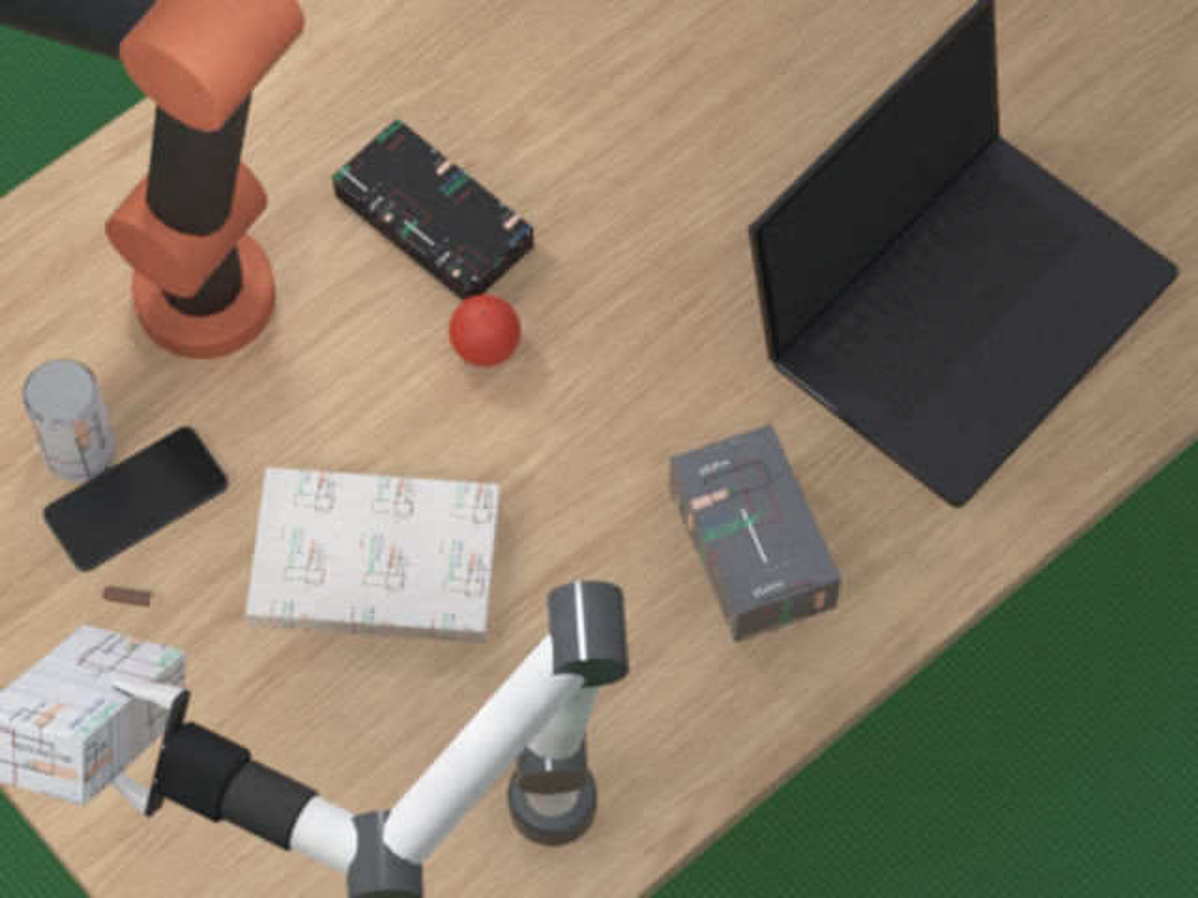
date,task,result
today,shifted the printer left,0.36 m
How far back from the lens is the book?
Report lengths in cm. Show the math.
Actual size ~ 21.1 cm
Opposite edges: (254, 546), (491, 563)
Size in the image = sqrt((491 - 254)**2 + (563 - 546)**2) = 238 px
Focal length ~ 3100 px
Distance = focal length * actual size / size in the image = 3100 * 21.1 / 238 = 274.8 cm
